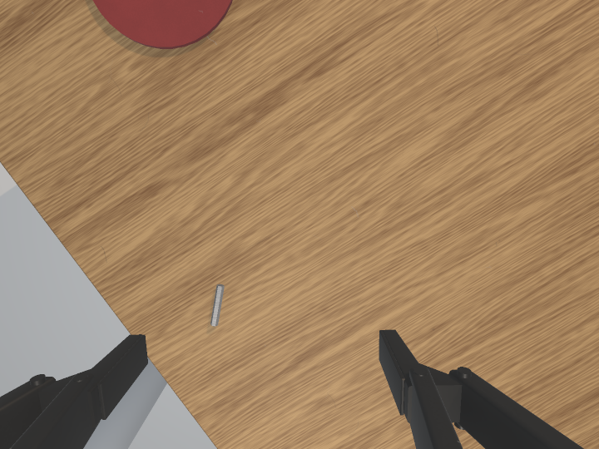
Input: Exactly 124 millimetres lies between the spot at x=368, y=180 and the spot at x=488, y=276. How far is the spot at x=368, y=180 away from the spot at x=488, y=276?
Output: 124 millimetres.
